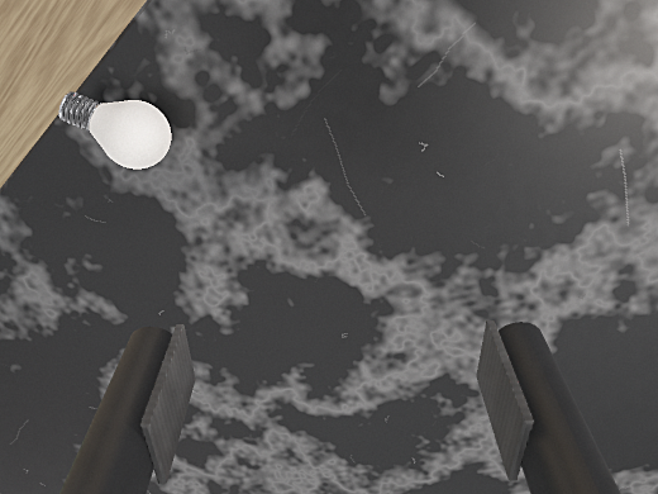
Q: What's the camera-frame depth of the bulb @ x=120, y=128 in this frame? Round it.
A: 0.22 meters.
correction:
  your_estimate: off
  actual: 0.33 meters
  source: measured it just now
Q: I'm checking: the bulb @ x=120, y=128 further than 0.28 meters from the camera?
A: Yes.
